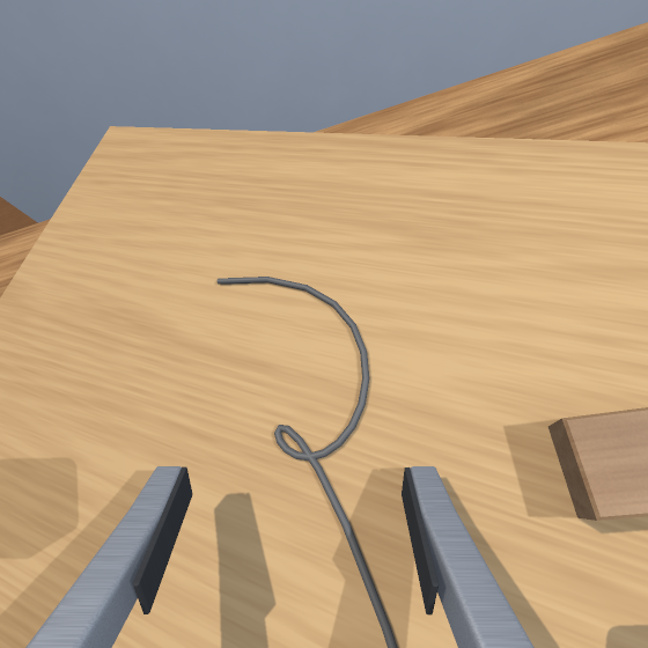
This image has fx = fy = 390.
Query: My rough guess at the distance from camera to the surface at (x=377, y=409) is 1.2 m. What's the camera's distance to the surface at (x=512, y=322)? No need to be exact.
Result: 0.16 m
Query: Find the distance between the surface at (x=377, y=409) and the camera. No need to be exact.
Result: 0.16 m
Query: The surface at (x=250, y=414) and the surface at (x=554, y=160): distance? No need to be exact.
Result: 0.18 m
